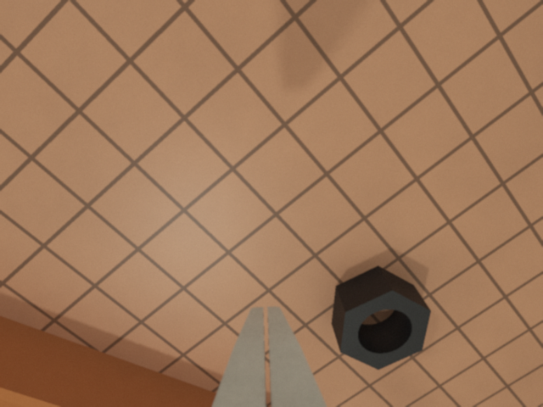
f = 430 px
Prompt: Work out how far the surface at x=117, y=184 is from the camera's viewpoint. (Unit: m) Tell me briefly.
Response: About 0.178 m.

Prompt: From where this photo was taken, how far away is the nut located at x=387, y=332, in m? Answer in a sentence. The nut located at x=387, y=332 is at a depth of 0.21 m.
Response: It's 0.21 m away.

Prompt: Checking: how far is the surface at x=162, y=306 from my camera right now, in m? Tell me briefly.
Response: 0.205 m from the camera.

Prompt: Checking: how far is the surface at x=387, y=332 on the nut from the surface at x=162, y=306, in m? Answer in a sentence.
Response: I get 0.109 m.

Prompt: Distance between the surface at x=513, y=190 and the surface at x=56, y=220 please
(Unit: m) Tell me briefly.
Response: 0.201 m

